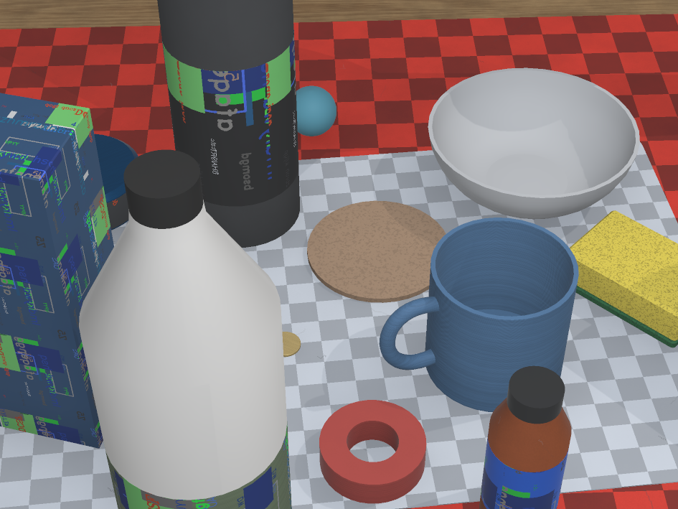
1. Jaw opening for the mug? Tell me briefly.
The mug: about 4 in.
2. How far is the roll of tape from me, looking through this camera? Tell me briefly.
Roughly 29.7 in.
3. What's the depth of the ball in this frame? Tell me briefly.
The camera is 38.9 in from the ball.
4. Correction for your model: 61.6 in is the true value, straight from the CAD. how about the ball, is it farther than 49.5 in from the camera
yes
